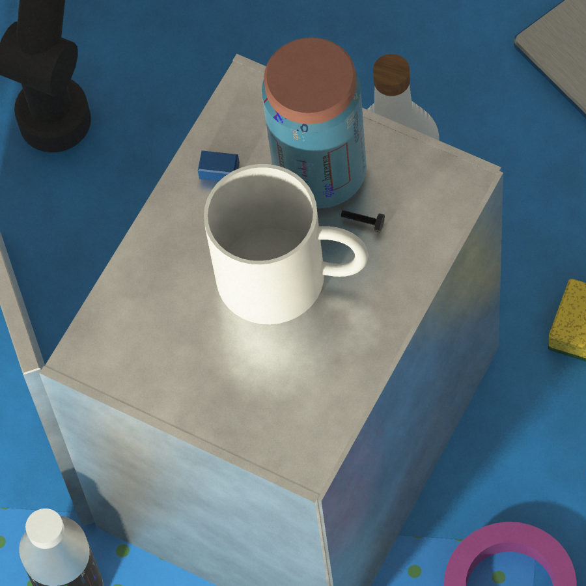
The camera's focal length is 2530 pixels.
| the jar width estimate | 0.07 m. |
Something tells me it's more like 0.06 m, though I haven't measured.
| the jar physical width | 0.07 m. |
